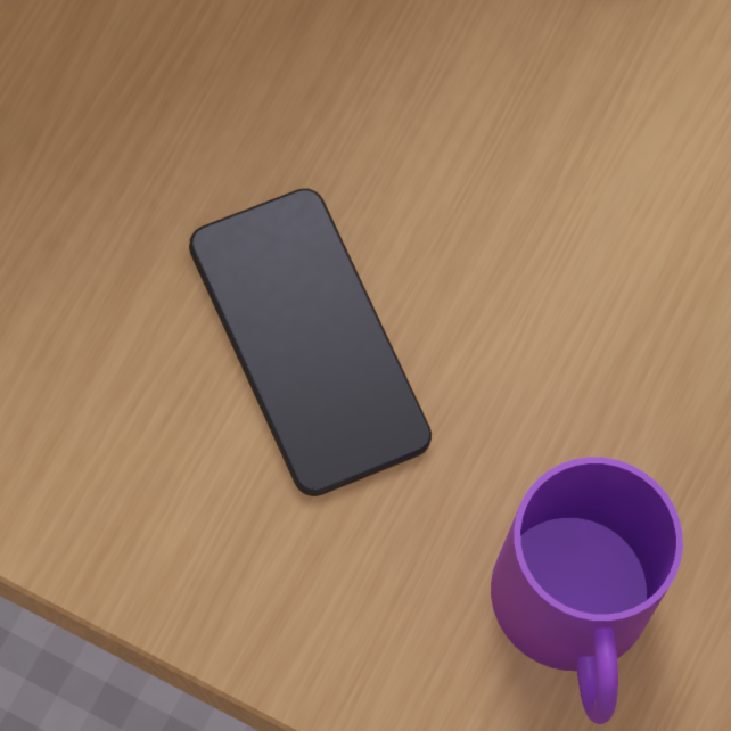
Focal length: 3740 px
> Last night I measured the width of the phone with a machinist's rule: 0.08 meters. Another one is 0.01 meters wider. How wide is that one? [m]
0.09 meters
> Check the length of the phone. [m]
0.17 meters
